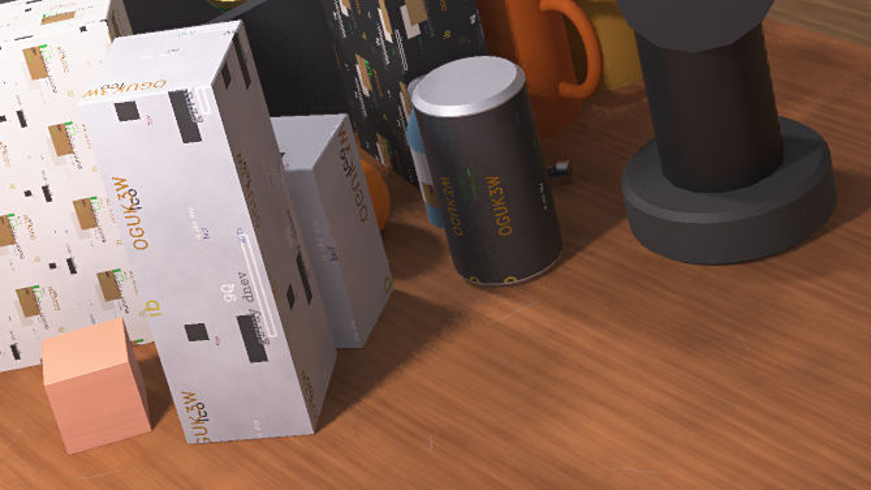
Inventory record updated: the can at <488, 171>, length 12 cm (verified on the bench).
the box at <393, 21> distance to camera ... 120 cm
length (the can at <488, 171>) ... 12 cm
